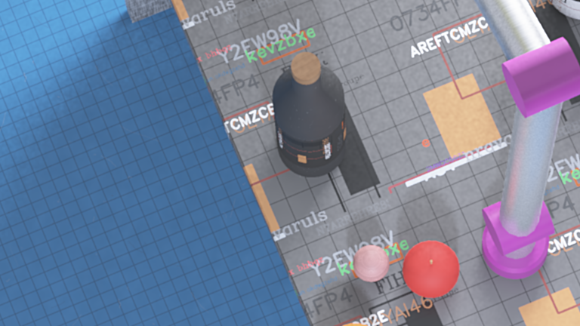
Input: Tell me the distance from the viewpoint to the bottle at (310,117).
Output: Around 3.96 m.
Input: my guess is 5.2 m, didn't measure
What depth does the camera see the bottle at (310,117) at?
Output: Around 3.96 m.
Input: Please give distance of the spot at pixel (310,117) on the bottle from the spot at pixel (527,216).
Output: Around 0.25 m.
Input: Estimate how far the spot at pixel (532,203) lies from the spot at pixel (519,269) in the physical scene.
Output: Around 0.25 m.
